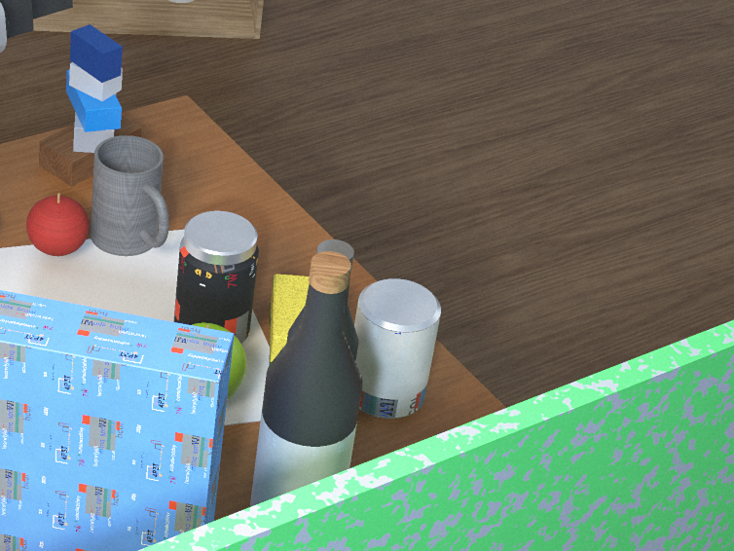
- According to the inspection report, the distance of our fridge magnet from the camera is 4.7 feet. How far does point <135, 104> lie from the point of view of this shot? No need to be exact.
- About 11 feet
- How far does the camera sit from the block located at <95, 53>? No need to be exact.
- About 7 feet
